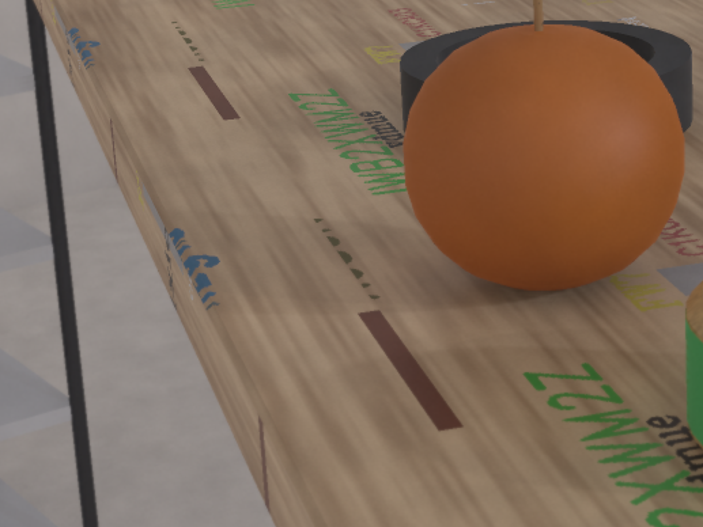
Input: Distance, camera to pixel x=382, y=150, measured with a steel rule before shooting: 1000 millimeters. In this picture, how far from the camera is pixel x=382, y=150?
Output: 1000 millimeters
